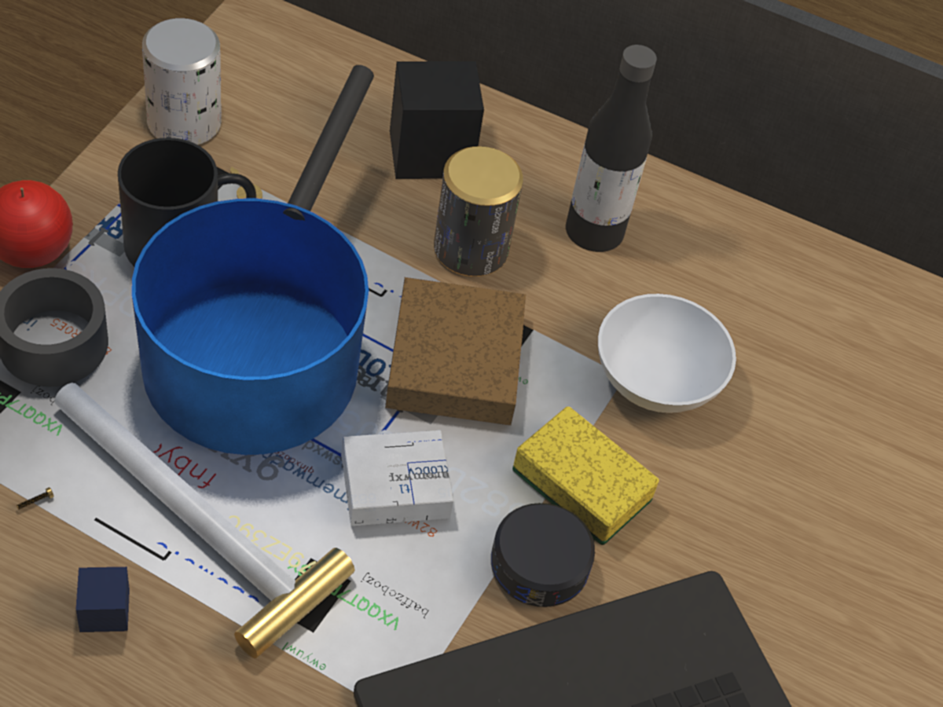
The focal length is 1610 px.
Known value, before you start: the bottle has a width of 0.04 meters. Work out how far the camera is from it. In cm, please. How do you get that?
Real size ≈ 4.0 cm (as stated)
Edge pixels: (585, 140), (646, 155)
Apparent size = √((646 − 585)² + (155 − 140)²) = 63 px
Distance from the camera = focal length × real size ÷ apparent size = 1610 × 4.0 ÷ 63 = 102.2 cm
